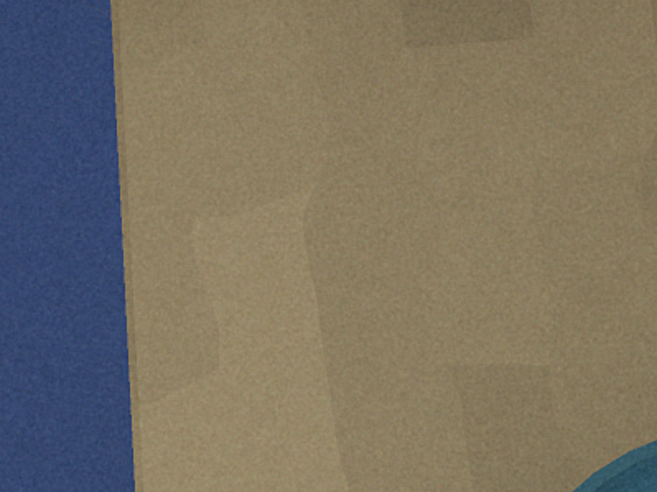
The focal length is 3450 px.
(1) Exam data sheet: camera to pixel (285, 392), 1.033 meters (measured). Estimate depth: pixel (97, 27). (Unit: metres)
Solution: approx. 2.166 meters
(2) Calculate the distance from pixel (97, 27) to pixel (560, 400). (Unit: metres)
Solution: approx. 1.174 meters
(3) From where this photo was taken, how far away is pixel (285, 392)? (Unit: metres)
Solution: 1.033 meters
